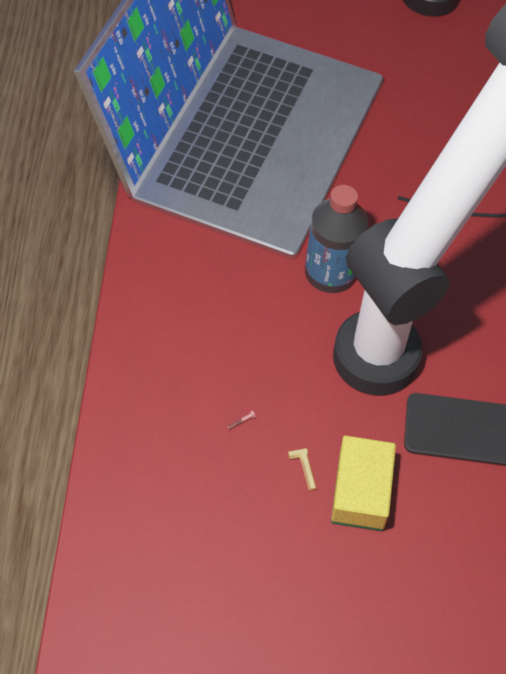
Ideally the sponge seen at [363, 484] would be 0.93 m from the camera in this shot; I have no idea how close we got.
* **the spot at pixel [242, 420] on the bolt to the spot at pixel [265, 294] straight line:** 0.18 m
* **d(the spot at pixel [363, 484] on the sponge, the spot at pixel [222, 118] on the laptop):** 0.56 m
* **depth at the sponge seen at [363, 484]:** 1.32 m
